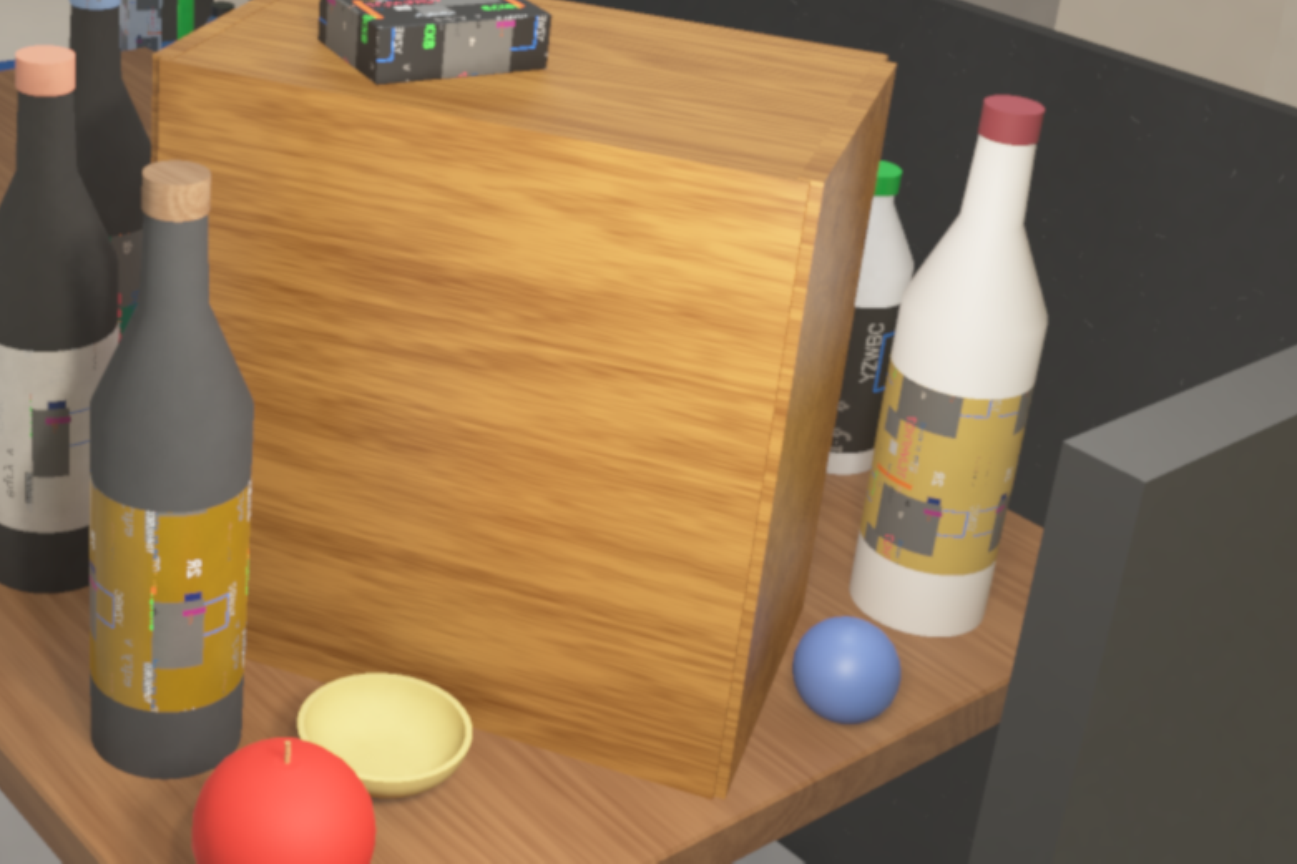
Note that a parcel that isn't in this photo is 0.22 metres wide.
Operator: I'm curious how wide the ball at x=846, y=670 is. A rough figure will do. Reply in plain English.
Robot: Just about 0.05 metres.
